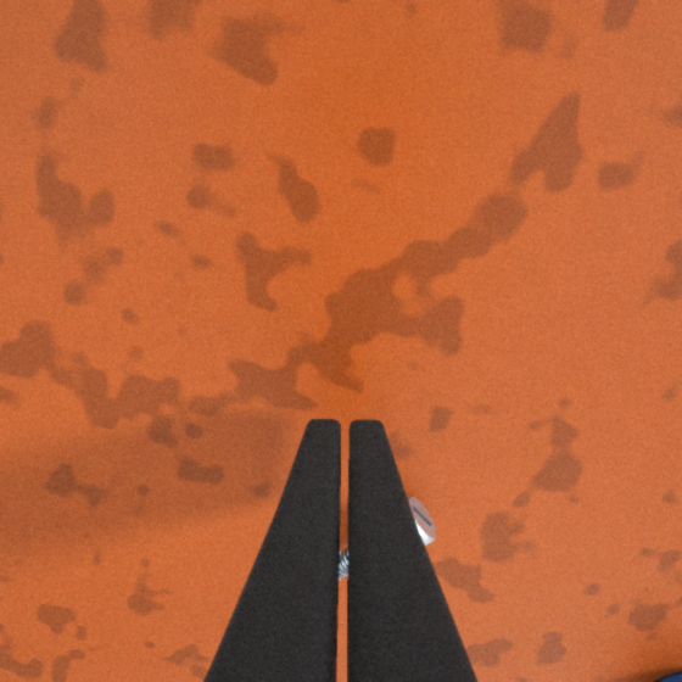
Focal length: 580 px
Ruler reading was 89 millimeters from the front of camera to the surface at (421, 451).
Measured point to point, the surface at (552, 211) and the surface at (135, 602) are 97 millimeters apart.
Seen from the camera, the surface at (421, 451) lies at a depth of 89 millimeters.
